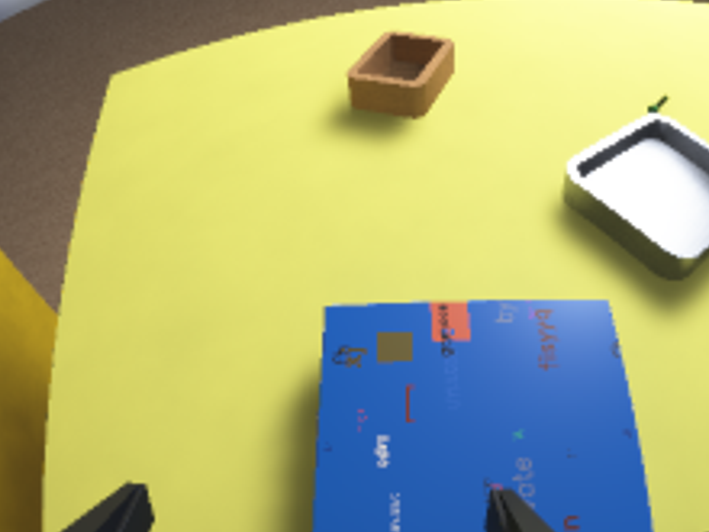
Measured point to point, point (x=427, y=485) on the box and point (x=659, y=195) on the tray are 27 centimeters apart.
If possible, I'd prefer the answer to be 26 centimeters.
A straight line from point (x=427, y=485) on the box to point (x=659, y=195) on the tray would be 27 centimeters long.
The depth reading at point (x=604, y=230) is 34 centimeters.
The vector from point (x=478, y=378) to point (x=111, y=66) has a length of 274 centimeters.
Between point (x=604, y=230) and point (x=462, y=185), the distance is 10 centimeters.
